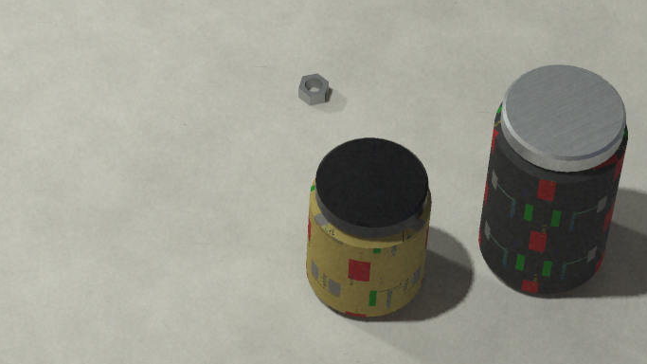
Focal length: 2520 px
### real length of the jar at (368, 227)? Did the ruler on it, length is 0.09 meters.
0.09 meters

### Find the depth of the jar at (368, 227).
1.19 meters

